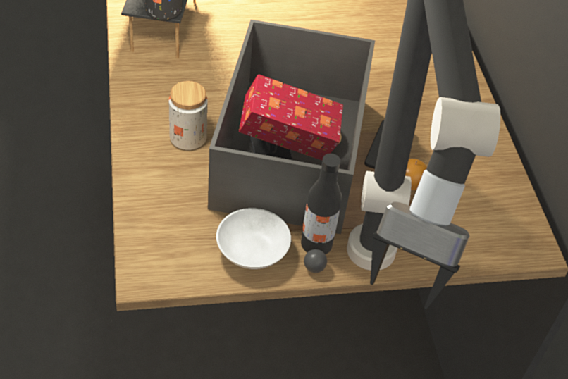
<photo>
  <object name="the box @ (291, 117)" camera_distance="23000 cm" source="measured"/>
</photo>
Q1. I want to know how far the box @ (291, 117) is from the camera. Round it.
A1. 23000 cm can't be right. It looks like about 159 cm.

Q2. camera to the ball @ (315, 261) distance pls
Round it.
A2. 159 cm.

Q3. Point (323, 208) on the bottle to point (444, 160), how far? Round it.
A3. 42 cm.

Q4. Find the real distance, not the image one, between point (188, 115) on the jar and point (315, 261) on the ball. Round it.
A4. 39 cm.

